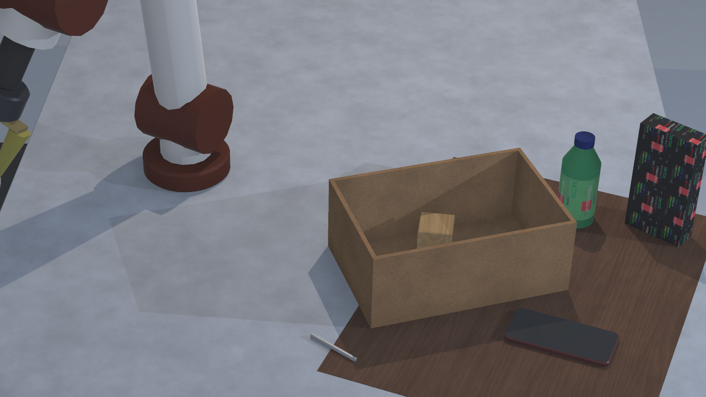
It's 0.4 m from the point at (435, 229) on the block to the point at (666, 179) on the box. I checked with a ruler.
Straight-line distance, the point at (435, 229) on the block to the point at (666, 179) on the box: 0.4 m.
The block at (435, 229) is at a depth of 2.47 m.
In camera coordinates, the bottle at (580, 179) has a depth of 2.52 m.
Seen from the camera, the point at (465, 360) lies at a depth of 2.29 m.
